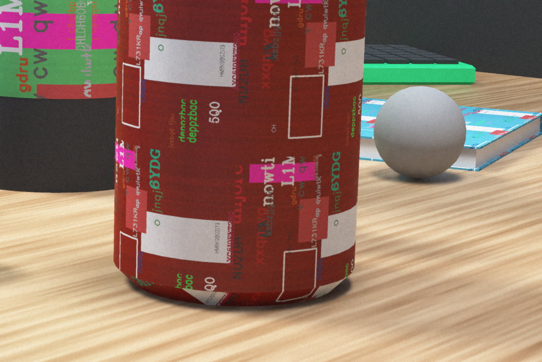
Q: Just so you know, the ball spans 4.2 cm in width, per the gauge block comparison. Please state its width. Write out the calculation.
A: True span = 4.2 cm (as stated)
Answer: 4.2 cm
